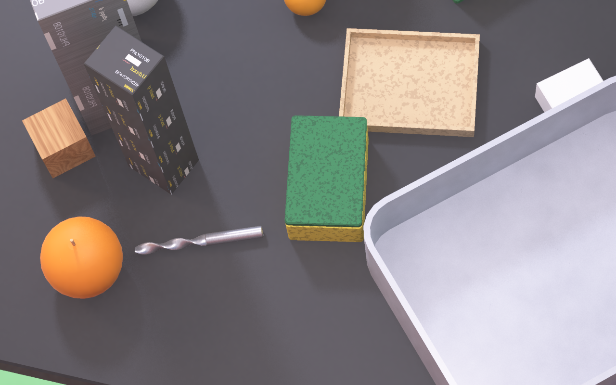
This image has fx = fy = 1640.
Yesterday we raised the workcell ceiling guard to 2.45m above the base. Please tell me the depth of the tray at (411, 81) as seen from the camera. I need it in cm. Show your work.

True size: about 11.4 cm
Opposite edges: (342, 78), (476, 85)
Size in the image = sqrt((476 - 342)^2 + (85 - 78)^2) = 134 px
Distance from the camera = focal length * true size / size in the image = 1640 * 11.4 / 134 = 139.5 cm
